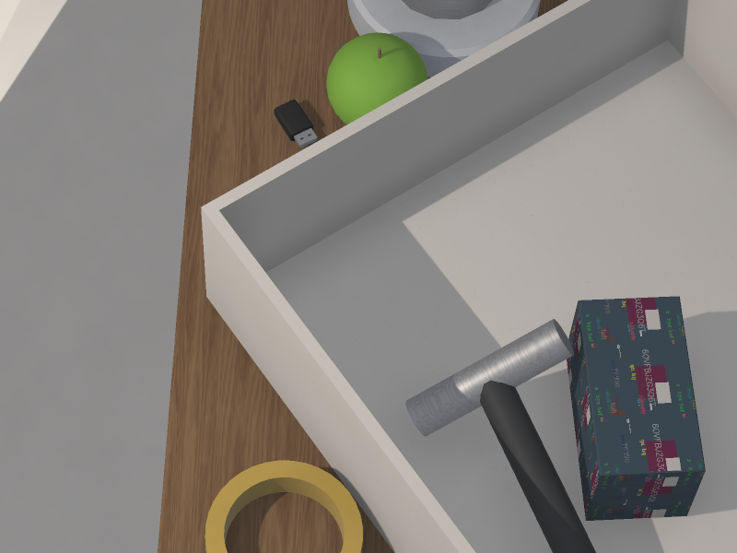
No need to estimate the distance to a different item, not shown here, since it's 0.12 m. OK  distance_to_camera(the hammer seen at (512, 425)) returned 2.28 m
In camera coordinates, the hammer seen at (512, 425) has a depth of 2.28 m.
